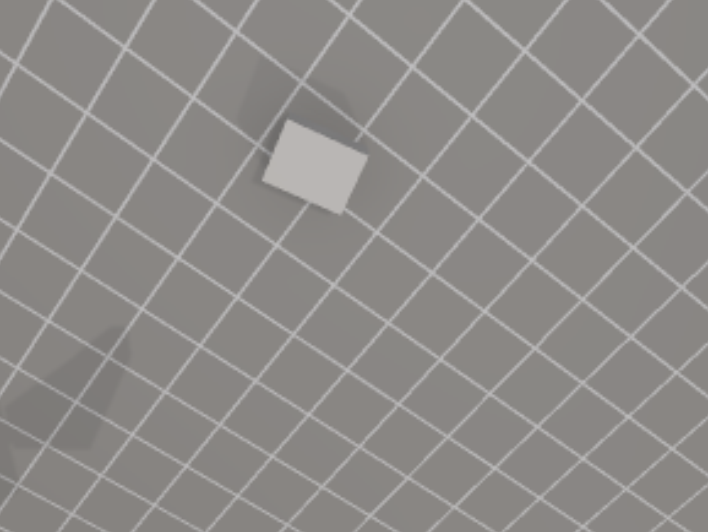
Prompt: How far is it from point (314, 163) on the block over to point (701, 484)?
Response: About 10.8 in

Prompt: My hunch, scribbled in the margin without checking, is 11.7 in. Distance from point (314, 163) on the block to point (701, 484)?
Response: About 10.8 in

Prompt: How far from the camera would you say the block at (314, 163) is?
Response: About 14.1 in

